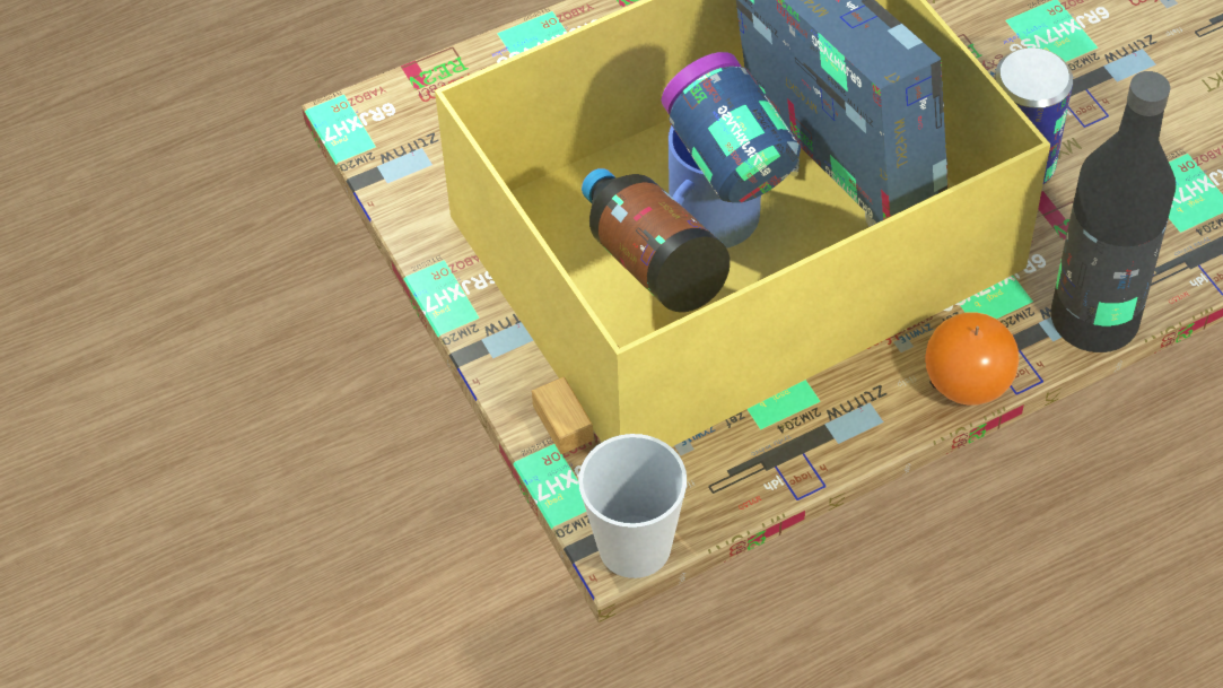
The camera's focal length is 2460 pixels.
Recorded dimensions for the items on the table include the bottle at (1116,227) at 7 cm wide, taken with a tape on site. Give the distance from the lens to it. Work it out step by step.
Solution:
Physical span = 7.0 cm (given)
Opposite edges: (1074, 199), (1167, 223)
Span in the image = √((1167 - 1074)² + (223 - 199)²) = 96 px
Distance = focal length × physical span / span in the image = 2460 × 7.0 / 96 = 179.4 cm
